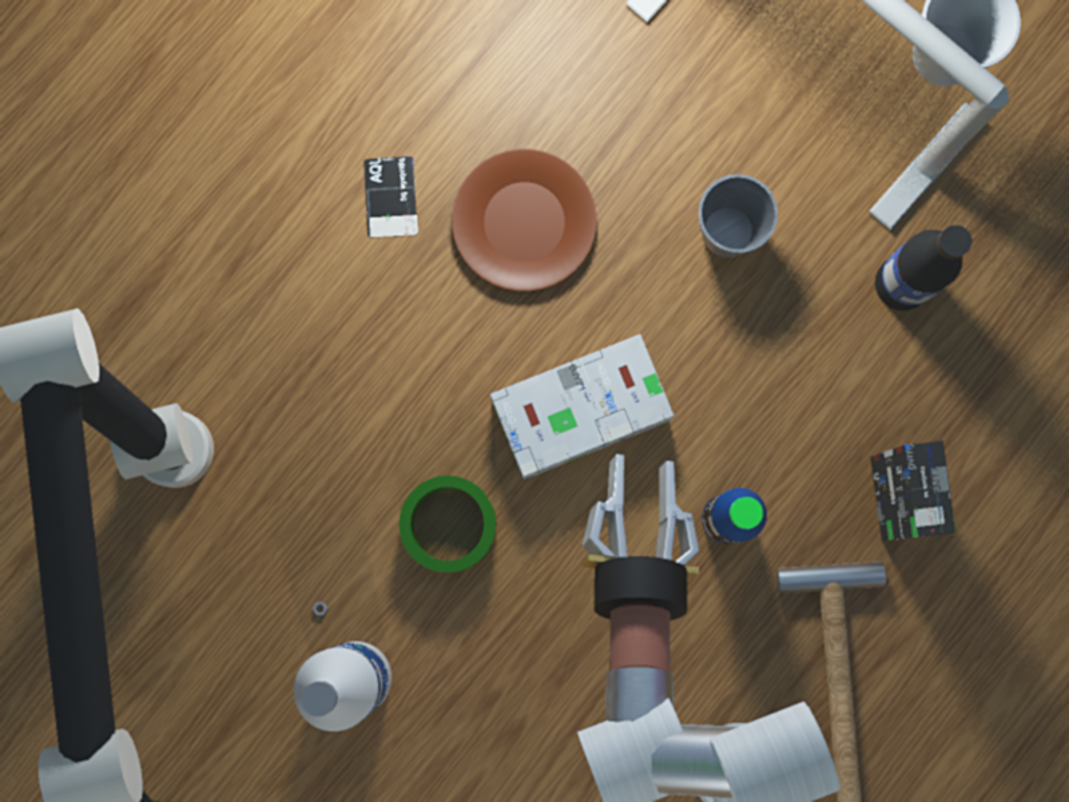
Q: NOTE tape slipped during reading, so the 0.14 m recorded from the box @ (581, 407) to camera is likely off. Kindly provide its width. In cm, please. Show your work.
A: Depth ≈ 172.8 cm
Opposite edges: (565, 364), (599, 448)
Size in the image = √((599 − 565)² + (448 − 364)²) = 91 px
Focal length ≈ 1680 px
Actual size = depth × size in the image / focal length = 172.8 × 91 / 1680 = 9.4 cm
